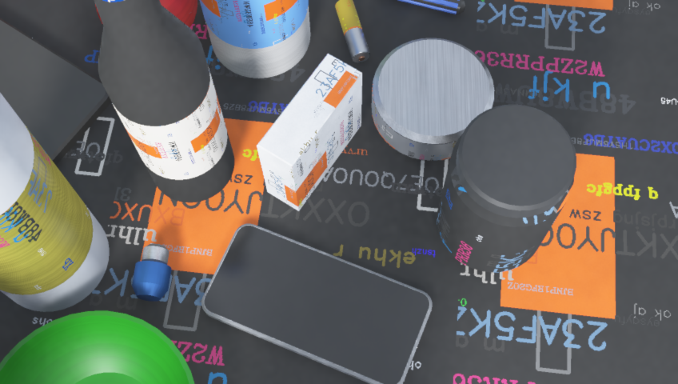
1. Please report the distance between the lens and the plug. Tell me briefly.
The plug sits 55.2 cm from the camera.
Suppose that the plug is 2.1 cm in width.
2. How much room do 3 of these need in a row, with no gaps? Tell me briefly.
It works out to 6.3 cm.
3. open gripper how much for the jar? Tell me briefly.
Edge to edge, the jar spans 6.5 cm.
